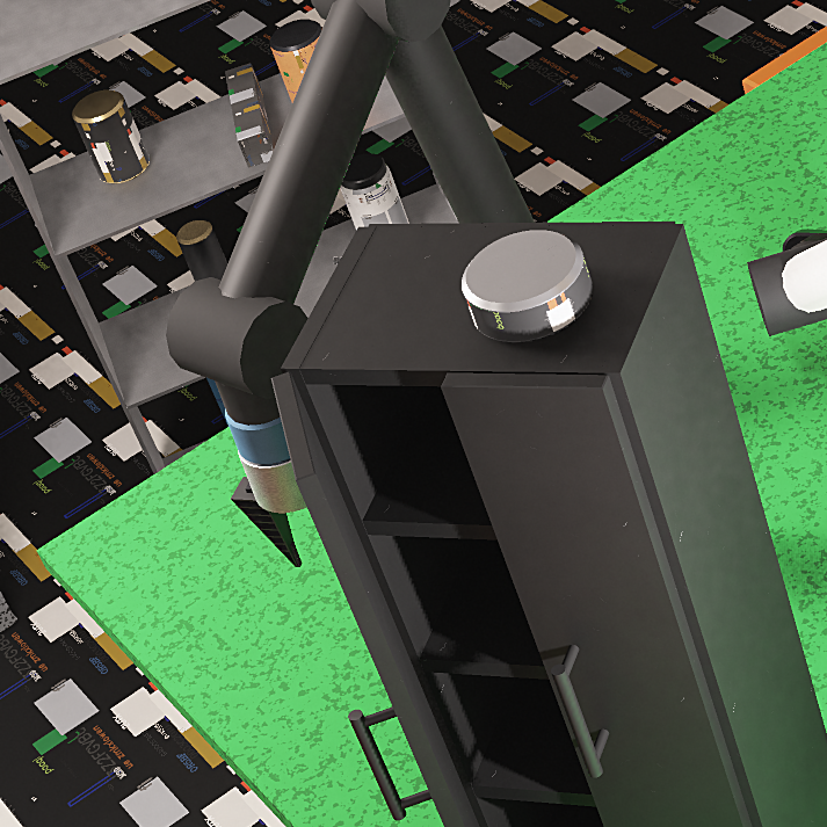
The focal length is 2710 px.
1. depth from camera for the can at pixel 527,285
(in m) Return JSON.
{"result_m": 1.81}
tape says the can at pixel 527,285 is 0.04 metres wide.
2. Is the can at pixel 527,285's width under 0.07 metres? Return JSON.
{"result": true}
